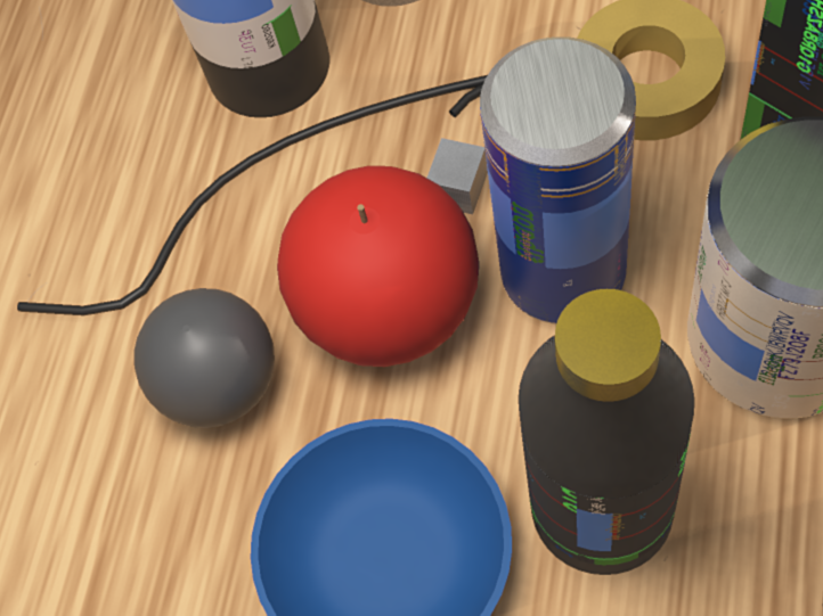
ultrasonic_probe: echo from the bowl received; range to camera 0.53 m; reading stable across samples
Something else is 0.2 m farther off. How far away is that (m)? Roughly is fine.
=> 0.73 m
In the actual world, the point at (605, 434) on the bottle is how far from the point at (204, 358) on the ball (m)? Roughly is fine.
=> About 0.18 m
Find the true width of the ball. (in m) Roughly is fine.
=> About 0.05 m
